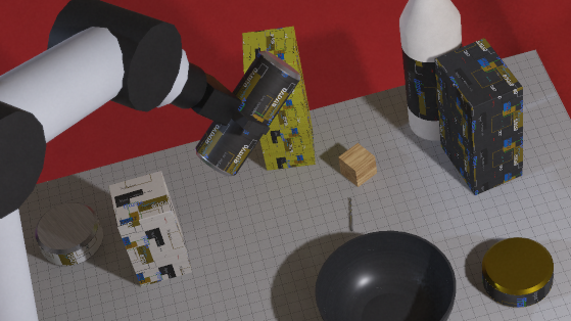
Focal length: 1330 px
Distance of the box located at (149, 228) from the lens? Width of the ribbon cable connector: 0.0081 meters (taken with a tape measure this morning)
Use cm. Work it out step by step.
Actual span ≈ 7.1 cm
Opposite edges: (121, 237), (177, 221)
Apparent span = √((177 - 121)² + (237 - 221)²) = 58 px
Depth = focal length × actual span / apparent span = 1330 × 7.1 / 58 = 162.8 cm
